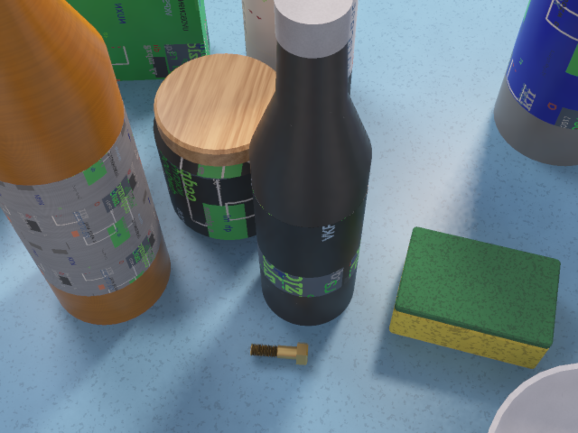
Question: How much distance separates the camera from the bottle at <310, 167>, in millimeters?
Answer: 324 mm

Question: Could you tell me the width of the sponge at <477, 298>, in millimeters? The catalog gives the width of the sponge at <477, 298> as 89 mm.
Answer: 89 mm

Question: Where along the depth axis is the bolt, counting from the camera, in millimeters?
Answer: 430 mm

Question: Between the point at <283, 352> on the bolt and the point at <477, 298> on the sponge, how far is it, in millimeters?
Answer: 118 mm

